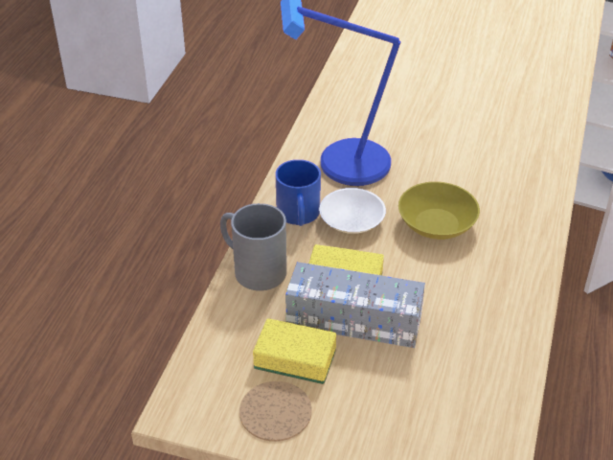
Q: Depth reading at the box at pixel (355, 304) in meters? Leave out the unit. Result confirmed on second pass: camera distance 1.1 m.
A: 1.1
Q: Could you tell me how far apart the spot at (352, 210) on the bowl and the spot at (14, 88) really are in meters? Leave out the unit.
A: 1.75
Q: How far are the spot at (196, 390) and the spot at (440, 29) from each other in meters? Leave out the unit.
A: 0.83
